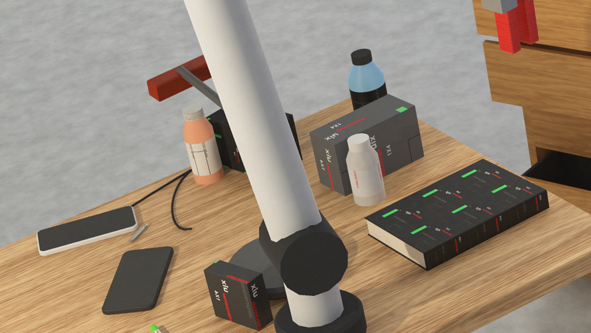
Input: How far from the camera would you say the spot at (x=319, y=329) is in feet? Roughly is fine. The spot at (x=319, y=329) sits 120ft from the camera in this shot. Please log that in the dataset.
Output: 120ft can't be right. It looks like about 6ft.
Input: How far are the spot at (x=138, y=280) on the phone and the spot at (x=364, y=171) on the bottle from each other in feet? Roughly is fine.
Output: About 1ft.
